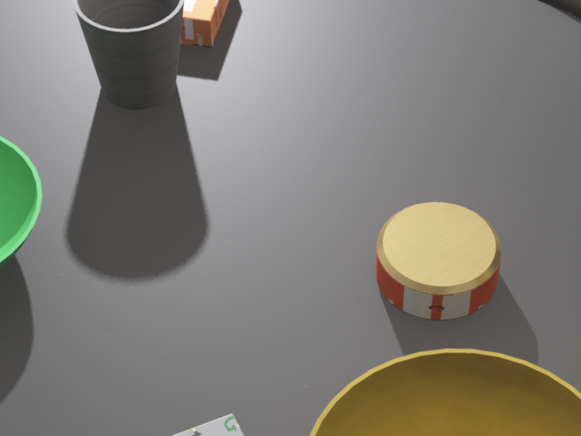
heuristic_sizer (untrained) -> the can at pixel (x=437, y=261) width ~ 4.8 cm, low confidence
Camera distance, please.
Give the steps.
Actual span ≈ 8.4 cm
Edges: (376, 258), (500, 264)
Span in pixels = √((500 - 376)² + (264 - 258)²) = 124 px
Focal length ≈ 1550 px
Distance from the camera = focal length · actual span / span in pixels = 1550 · 8.4 / 124 = 105.0 cm
